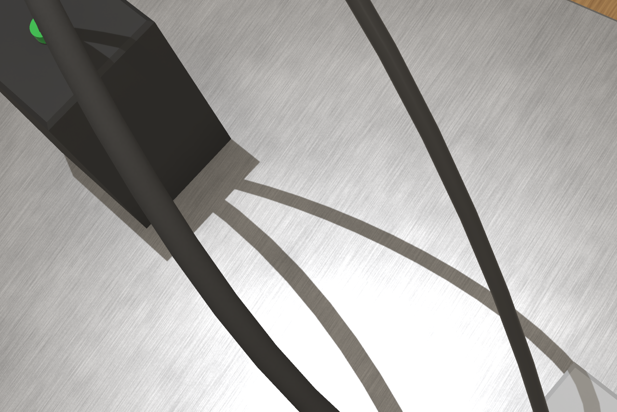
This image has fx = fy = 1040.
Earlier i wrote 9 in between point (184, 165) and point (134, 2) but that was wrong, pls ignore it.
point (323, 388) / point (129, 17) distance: 7 in.
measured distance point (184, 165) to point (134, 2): 5 in.
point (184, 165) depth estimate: 20 in.
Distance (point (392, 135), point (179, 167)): 4 in.
